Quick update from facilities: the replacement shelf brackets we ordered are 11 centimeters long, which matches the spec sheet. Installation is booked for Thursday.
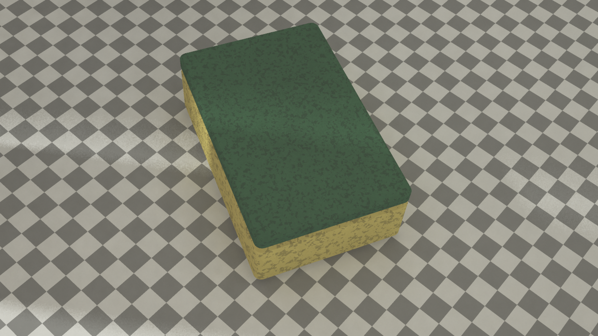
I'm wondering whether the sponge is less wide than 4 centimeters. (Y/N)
N

